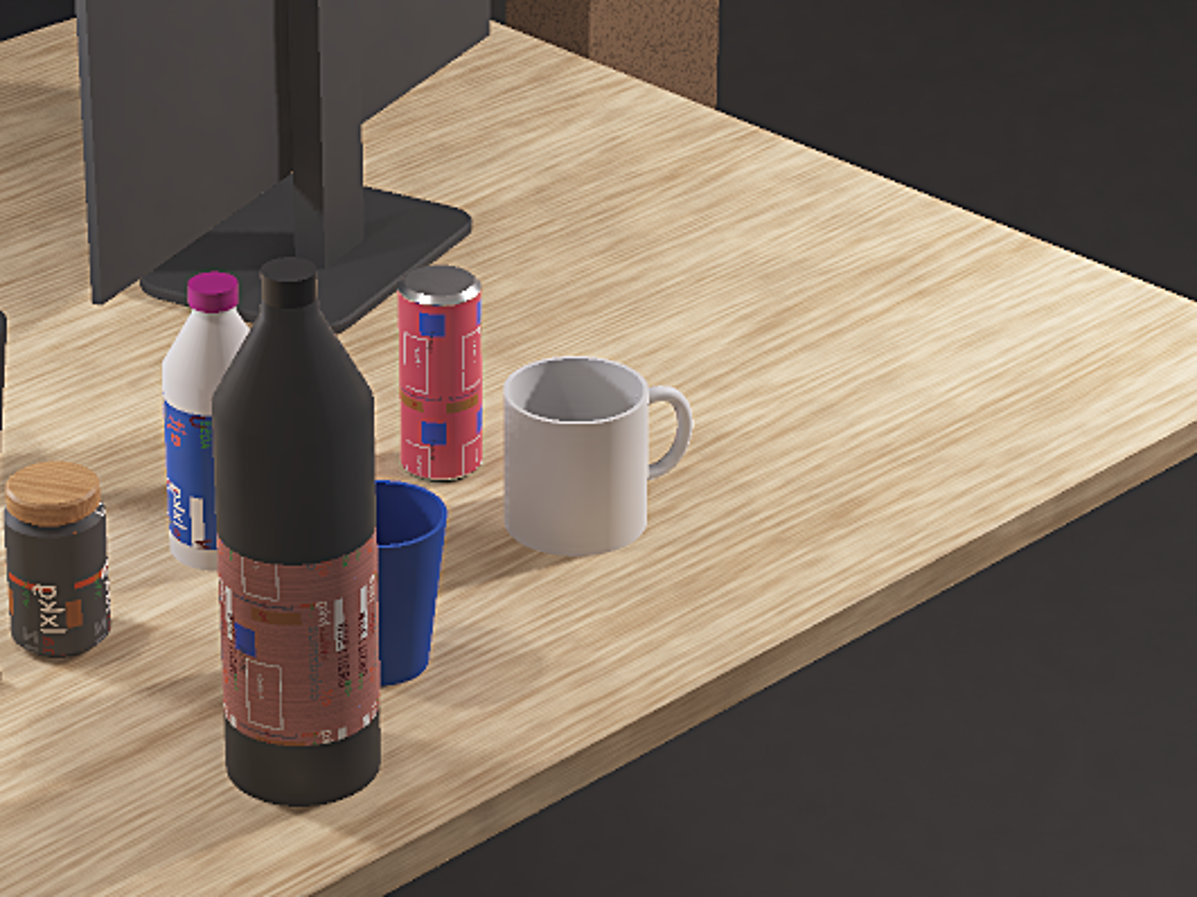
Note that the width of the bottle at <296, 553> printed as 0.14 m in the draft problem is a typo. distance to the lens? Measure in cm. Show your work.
True size ≈ 8.5 cm
Edges: (218, 534), (375, 529)
Size in the image = √((375 - 218)² + (534 - 529)²) = 157 px
Focal length ≈ 3770 px
Depth = focal length · true size / size in the image = 3770 · 8.5 / 157 = 204.1 cm
